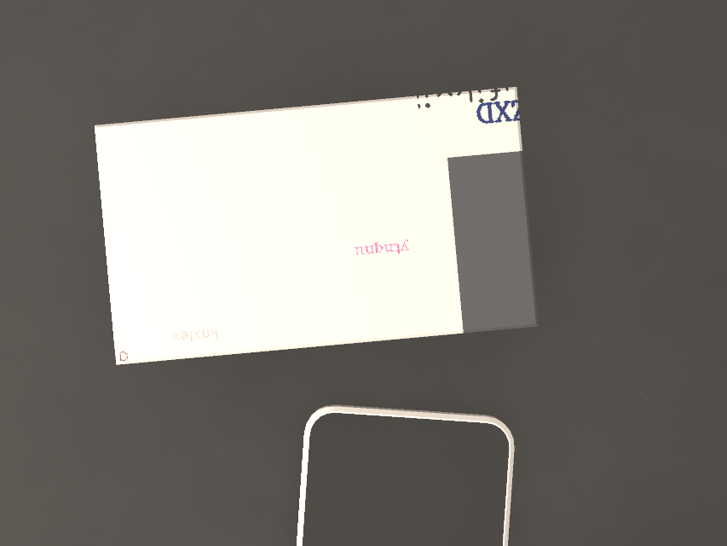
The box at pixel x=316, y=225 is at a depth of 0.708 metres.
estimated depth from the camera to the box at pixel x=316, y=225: 0.708 metres
